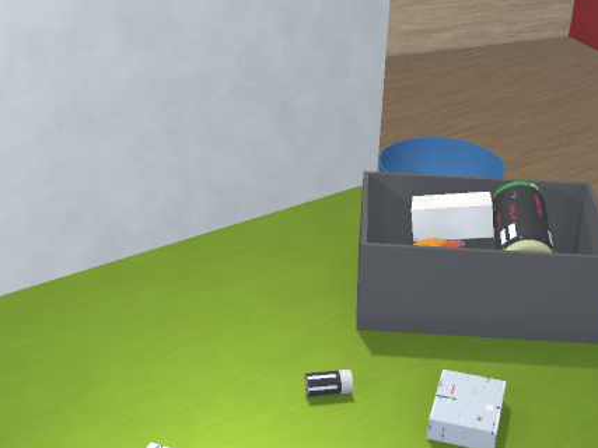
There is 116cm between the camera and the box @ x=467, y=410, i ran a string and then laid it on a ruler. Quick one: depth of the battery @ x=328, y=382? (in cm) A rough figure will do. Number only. 121
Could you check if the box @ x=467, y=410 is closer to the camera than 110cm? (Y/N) N
